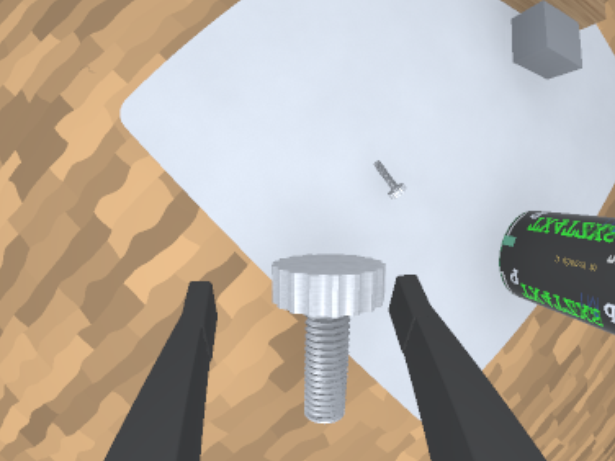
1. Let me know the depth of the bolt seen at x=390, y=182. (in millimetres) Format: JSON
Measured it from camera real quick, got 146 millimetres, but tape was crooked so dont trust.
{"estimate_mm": 175}
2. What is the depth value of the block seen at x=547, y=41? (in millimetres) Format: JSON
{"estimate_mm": 157}
